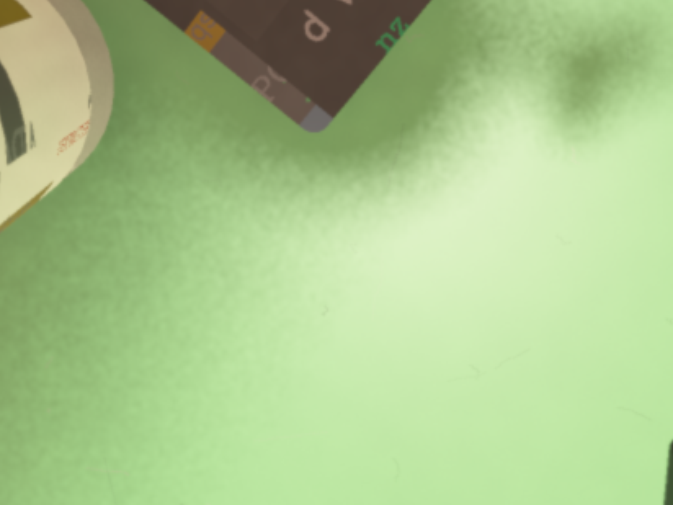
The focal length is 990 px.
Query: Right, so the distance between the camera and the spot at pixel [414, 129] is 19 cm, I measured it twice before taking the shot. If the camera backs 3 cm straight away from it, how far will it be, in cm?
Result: 22 cm.
